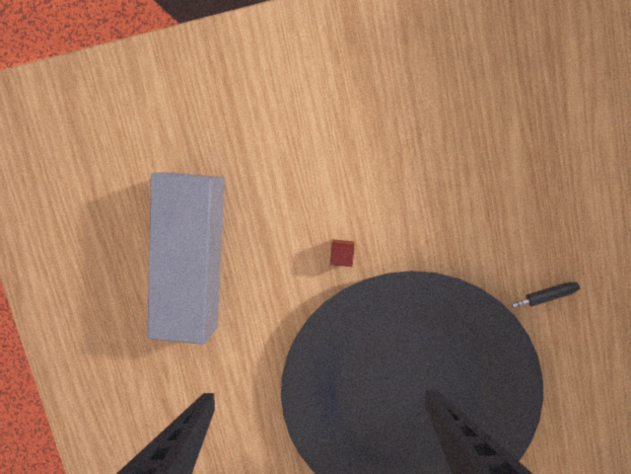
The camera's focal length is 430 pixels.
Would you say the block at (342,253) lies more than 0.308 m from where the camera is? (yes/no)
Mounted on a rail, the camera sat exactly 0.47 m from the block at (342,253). Yes.
